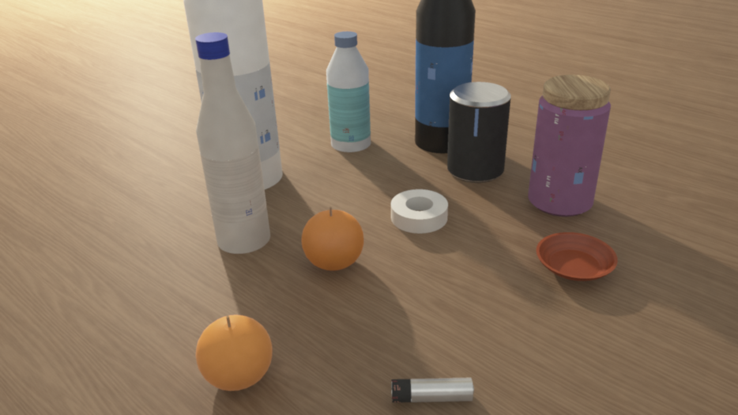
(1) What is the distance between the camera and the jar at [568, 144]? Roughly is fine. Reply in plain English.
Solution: The camera is separated from the jar at [568, 144] by 0.7 m.
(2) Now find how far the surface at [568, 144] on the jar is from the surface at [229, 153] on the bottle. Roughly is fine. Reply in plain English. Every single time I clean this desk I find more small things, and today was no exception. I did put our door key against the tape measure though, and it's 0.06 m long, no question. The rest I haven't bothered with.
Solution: Straight-line distance, the surface at [229, 153] on the bottle to the surface at [568, 144] on the jar: 0.36 m.
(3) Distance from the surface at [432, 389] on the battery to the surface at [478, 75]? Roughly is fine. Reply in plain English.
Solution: Going straight from the surface at [432, 389] on the battery to the surface at [478, 75] covers 0.75 m.
